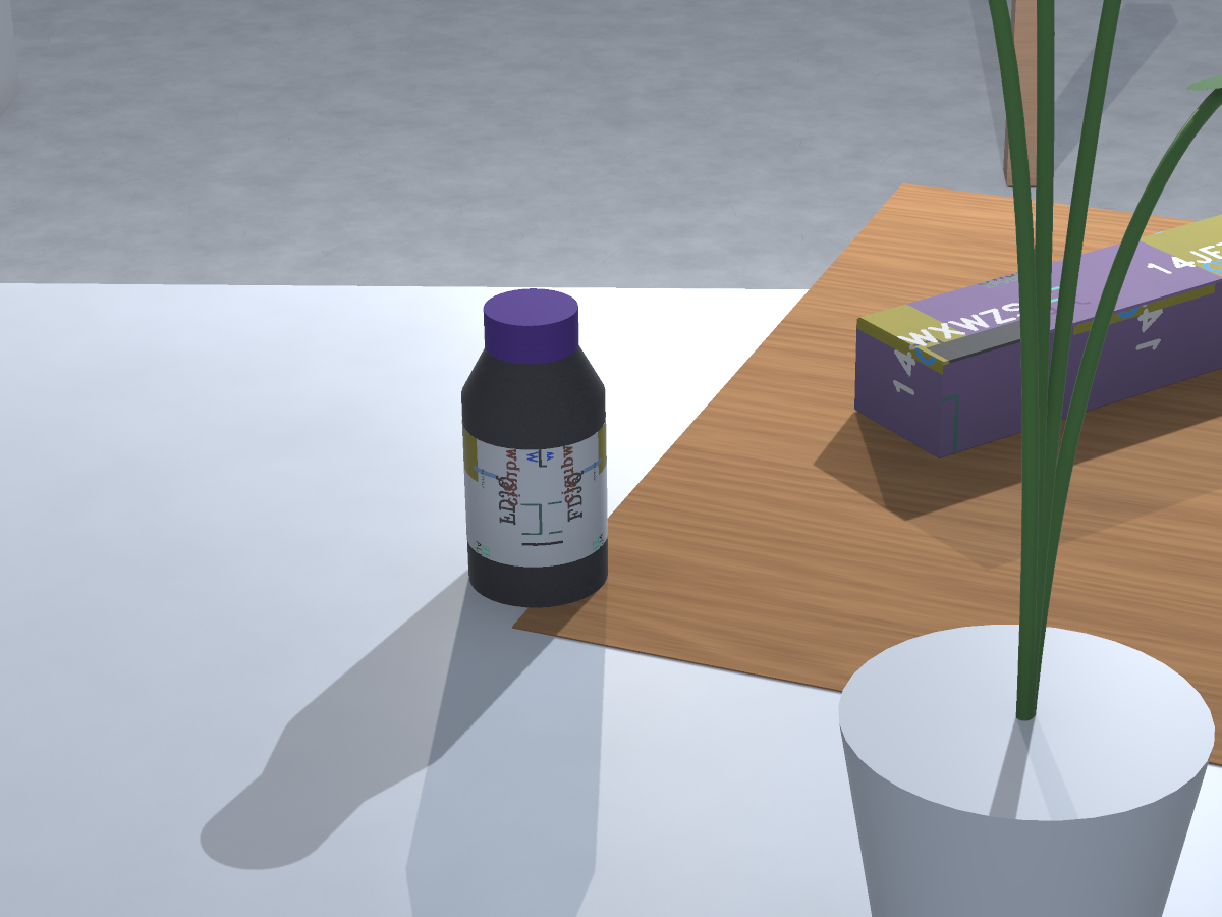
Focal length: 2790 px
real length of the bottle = 4.1in
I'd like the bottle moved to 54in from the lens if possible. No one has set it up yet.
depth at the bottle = 34.6in
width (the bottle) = 1.8in
